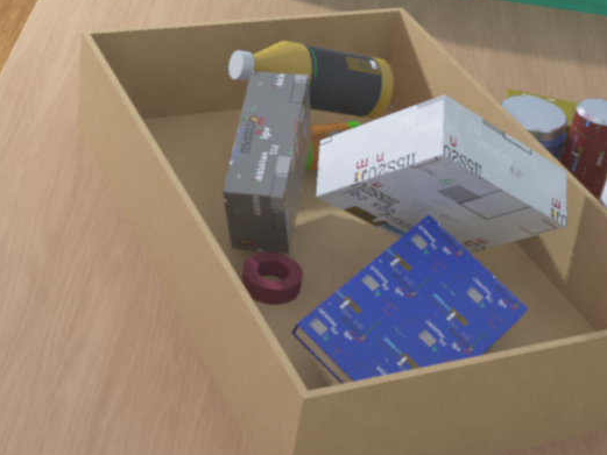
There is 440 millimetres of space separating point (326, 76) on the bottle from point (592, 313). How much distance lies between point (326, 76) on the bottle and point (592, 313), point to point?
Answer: 440 millimetres.
